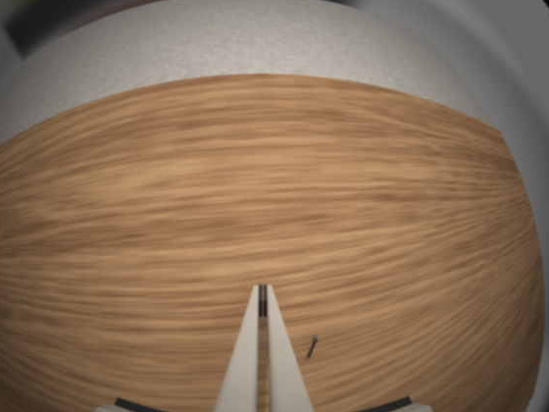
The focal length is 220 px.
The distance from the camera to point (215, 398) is 0.13 metres.
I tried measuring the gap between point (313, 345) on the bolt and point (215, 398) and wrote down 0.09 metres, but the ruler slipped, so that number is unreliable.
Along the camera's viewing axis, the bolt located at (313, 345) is 0.15 metres out.
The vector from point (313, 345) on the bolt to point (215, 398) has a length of 0.1 metres.
